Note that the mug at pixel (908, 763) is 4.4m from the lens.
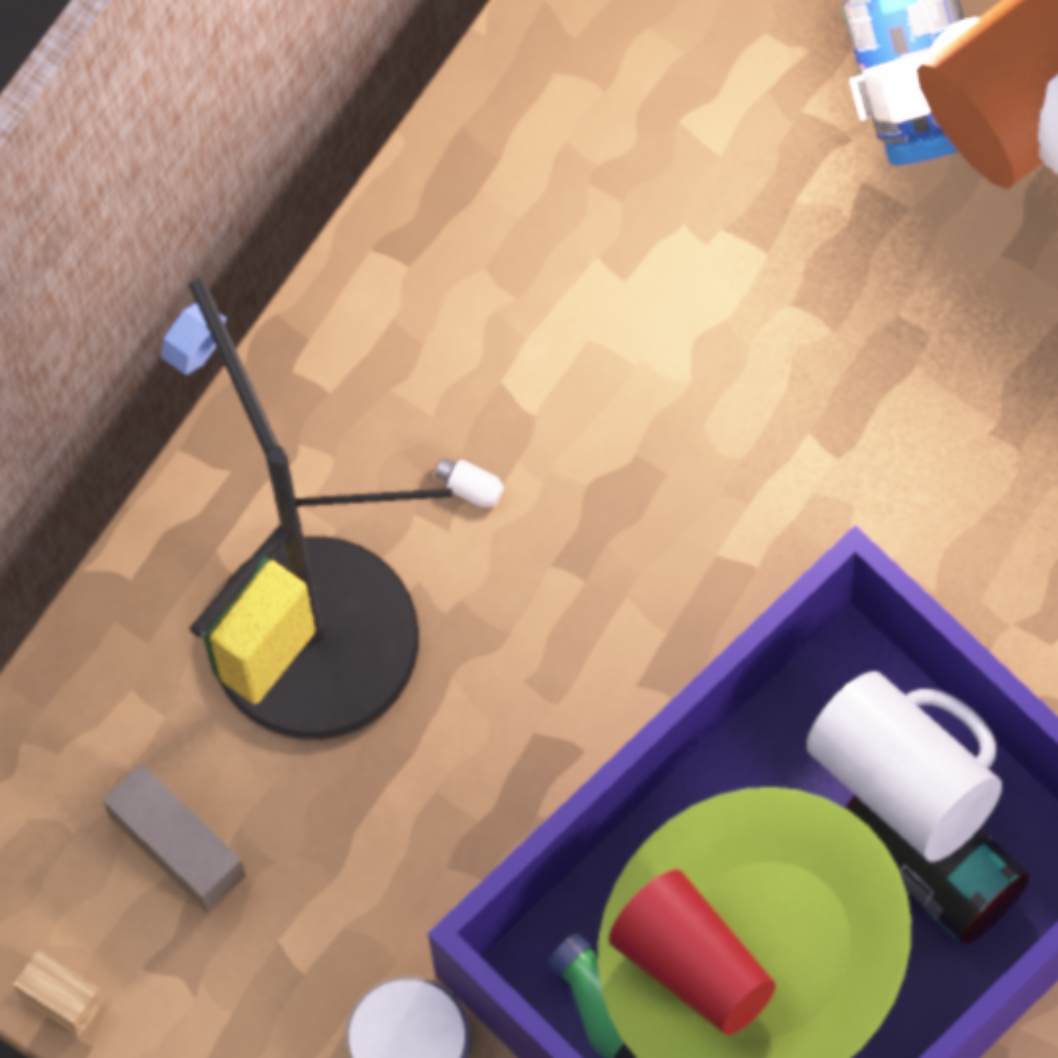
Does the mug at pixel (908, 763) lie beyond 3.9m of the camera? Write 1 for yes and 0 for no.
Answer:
1
